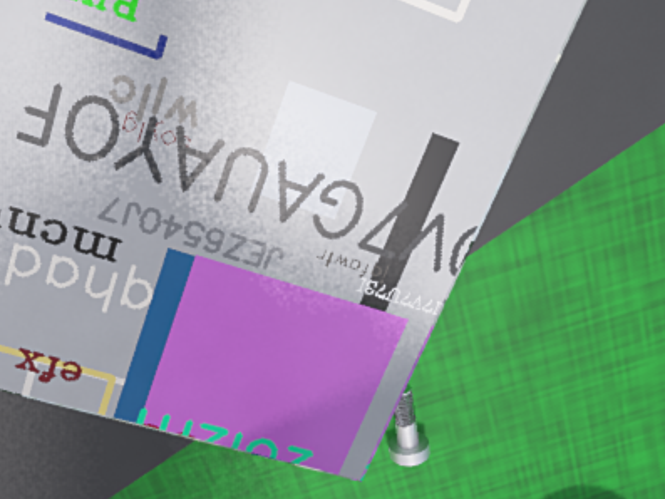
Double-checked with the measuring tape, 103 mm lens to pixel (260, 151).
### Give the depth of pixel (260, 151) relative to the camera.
You said it's 103 mm.

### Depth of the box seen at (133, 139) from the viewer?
It's 100 mm away.

